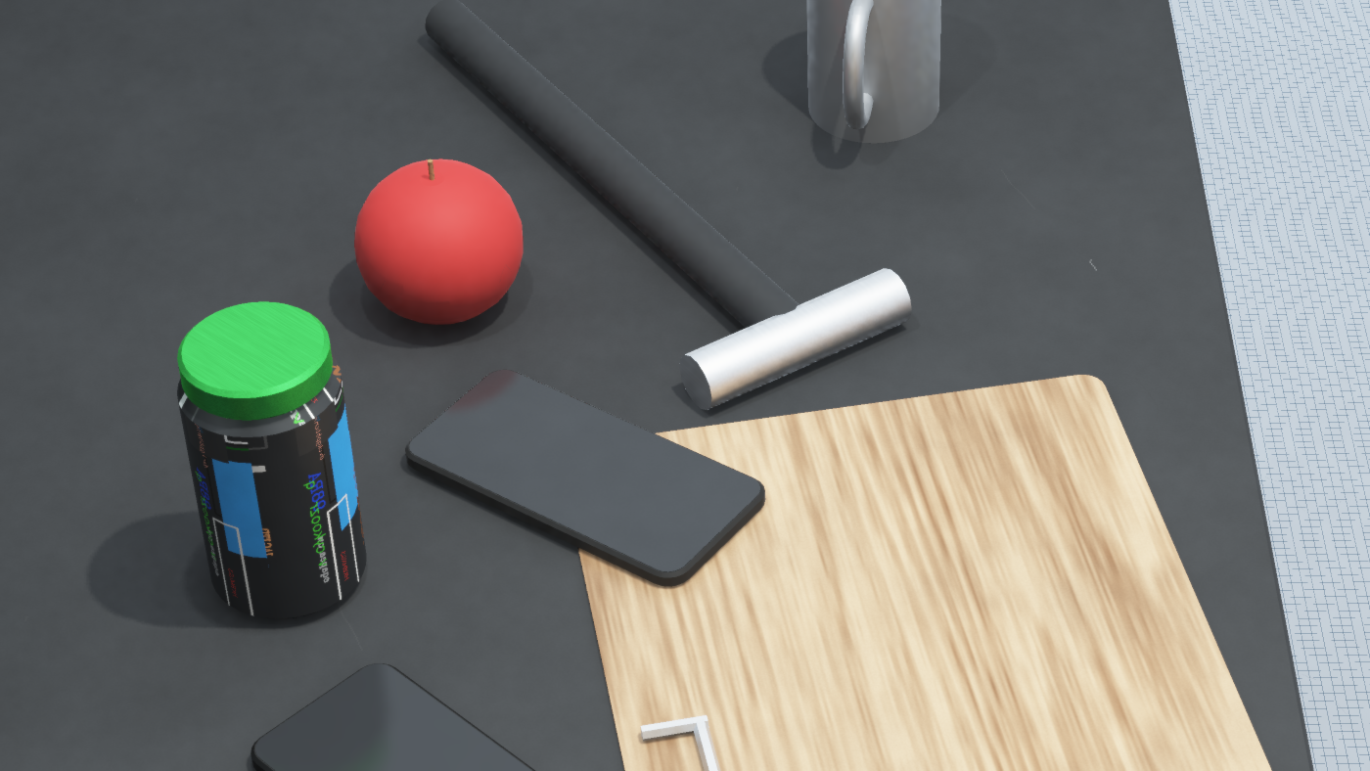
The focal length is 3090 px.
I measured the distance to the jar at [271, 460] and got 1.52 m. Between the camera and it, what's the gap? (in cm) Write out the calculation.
Distance = 152.0 cm, as given
So the depth is 152.0 cm.
